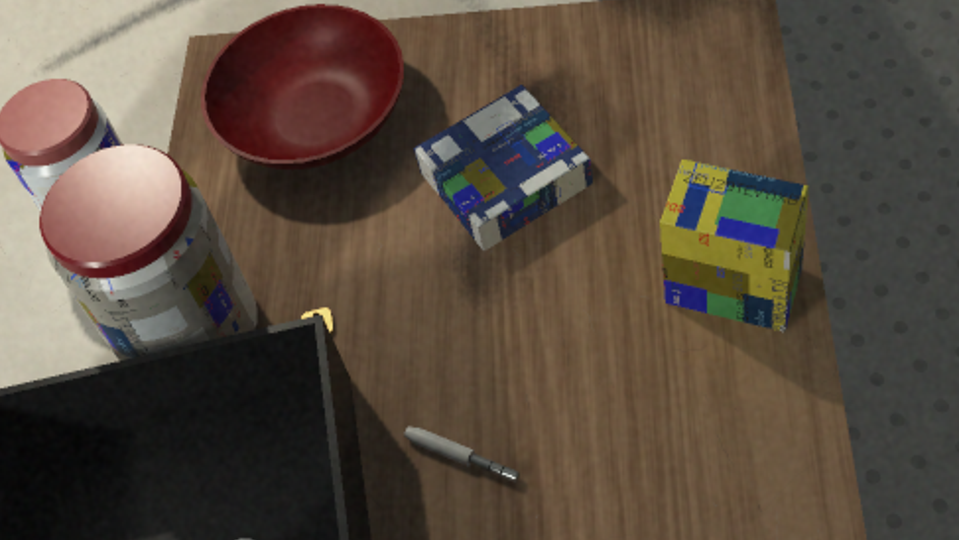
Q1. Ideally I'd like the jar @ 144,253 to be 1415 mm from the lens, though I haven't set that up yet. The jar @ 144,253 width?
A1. 83 mm

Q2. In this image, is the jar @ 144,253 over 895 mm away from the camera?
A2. no

